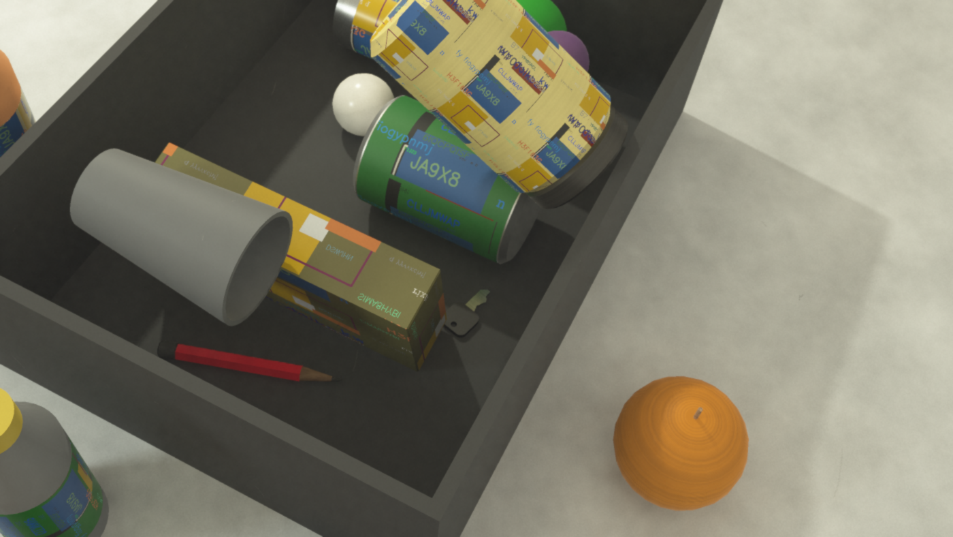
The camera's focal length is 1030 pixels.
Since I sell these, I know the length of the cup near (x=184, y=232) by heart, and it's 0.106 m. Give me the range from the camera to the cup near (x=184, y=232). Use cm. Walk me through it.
Physical span ≈ 10.6 cm (given)
Endpoints: (93, 160), (274, 279)
Span in pixels = √((274 − 93)² + (279 − 160)²) = 217 px
Distance = focal length × physical span ÷ span in pixels = 1030 × 10.6 ÷ 217 = 50.3 cm
